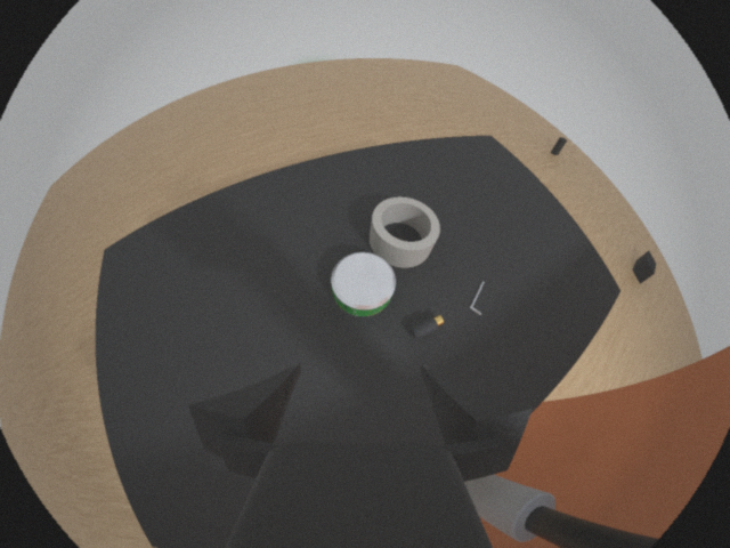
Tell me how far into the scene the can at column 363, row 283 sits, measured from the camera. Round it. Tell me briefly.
32 centimetres or so.
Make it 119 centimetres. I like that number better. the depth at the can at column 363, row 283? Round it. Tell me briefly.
32 centimetres or so.
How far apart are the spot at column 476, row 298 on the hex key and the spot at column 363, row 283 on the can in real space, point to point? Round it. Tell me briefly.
~18 centimetres
